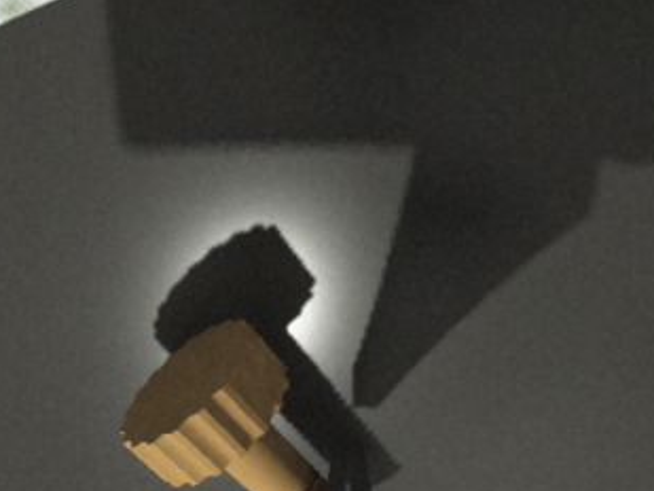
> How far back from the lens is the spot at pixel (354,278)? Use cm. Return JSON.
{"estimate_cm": 12.5}
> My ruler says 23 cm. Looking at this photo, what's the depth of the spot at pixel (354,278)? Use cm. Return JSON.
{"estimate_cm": 23}
